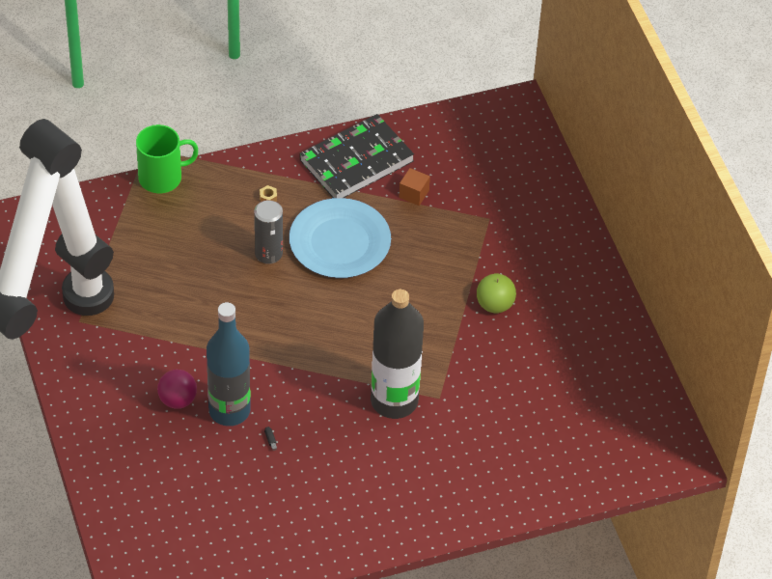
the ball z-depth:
4.78 metres
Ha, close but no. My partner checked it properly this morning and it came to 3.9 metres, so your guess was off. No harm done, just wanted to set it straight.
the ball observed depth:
3.9 metres
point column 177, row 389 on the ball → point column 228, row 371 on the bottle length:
0.12 metres
